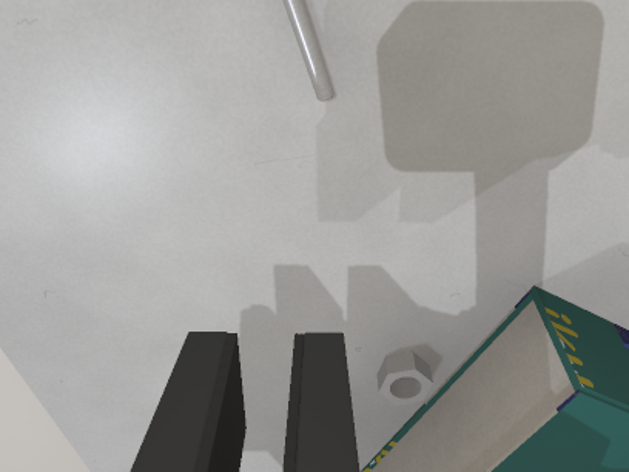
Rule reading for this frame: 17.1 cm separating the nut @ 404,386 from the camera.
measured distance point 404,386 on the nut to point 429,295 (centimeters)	3.4
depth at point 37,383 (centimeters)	17.7
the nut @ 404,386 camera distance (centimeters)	17.1
